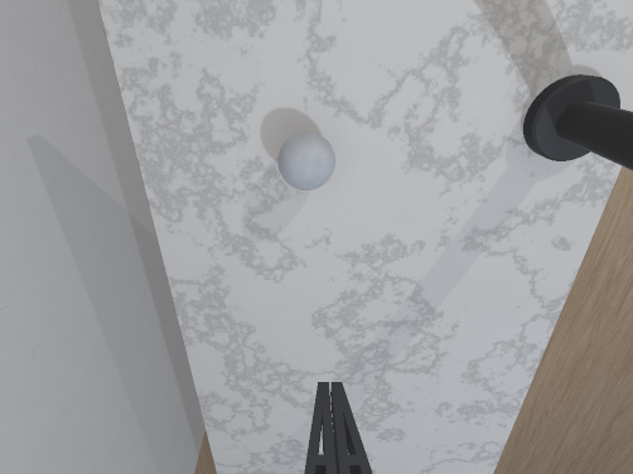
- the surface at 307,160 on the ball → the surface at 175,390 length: 50 in
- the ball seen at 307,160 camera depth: 13.9 in
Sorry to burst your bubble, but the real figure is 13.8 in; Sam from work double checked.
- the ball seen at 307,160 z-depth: 13.8 in
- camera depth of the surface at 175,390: 51.3 in
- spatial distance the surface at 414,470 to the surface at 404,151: 26.8 in
